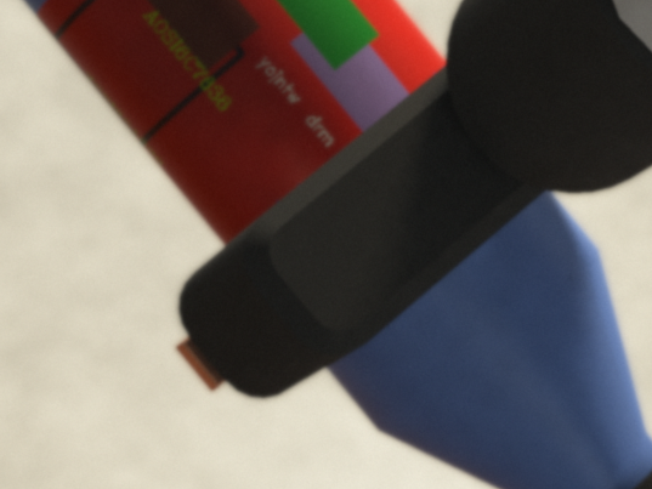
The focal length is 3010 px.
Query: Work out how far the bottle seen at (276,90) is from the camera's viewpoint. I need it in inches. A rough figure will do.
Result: 23 inches.
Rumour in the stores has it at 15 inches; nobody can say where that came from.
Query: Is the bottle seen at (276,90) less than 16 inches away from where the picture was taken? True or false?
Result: False.
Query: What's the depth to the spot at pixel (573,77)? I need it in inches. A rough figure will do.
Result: 18 inches.
